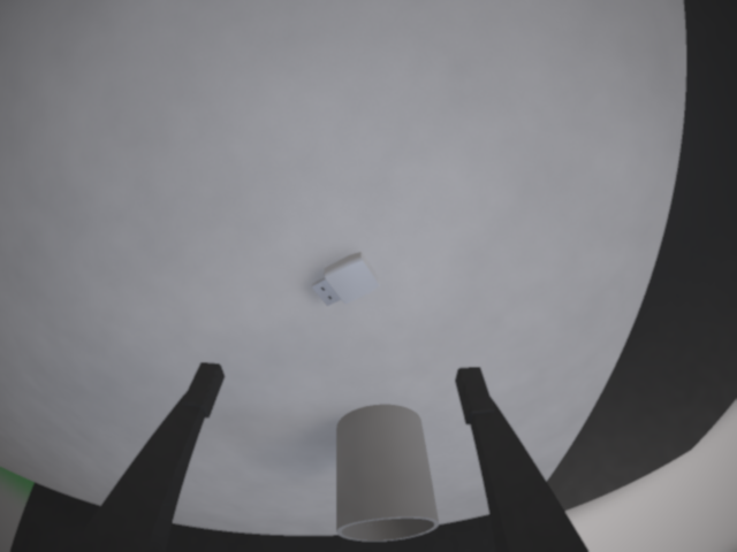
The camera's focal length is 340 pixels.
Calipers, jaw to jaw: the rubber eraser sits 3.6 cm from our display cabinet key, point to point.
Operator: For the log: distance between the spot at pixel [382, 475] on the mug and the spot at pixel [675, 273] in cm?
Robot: 170.7
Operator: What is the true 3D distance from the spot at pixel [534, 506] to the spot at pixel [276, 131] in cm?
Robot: 15.8
